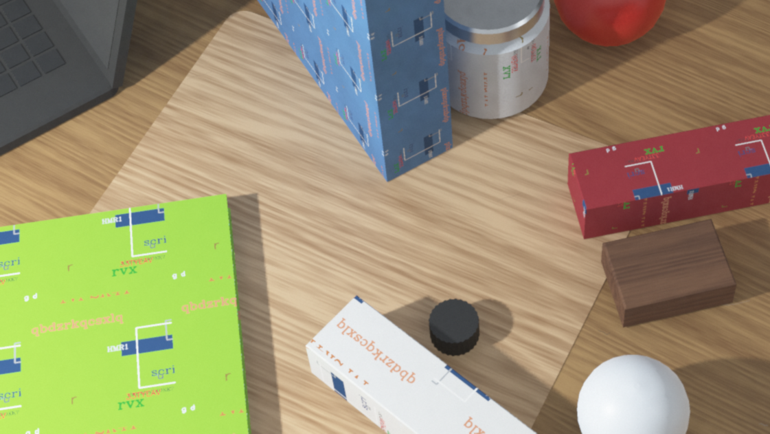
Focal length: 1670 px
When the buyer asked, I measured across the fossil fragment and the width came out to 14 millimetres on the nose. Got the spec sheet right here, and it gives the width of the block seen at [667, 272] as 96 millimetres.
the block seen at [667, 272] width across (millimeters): 96
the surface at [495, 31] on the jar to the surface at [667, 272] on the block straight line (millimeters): 240
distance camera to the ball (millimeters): 1222
